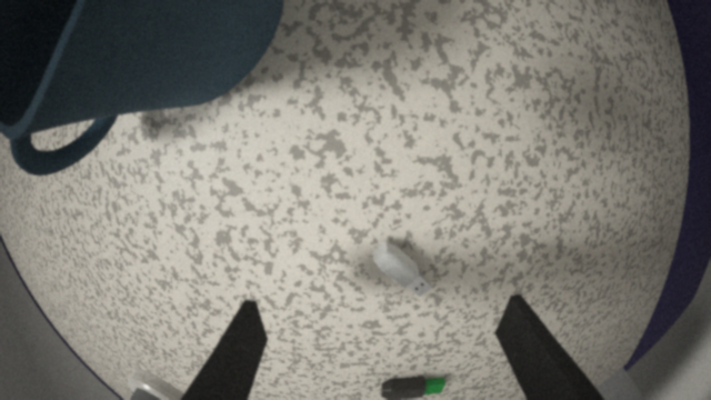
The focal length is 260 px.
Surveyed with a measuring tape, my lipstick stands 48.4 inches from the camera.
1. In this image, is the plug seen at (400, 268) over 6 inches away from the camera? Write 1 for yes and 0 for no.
0
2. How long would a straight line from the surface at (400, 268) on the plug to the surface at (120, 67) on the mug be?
About 4.6 inches.
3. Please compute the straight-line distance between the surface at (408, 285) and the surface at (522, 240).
I get 2.7 inches.
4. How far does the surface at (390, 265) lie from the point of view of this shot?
Its depth is about 4.3 inches.
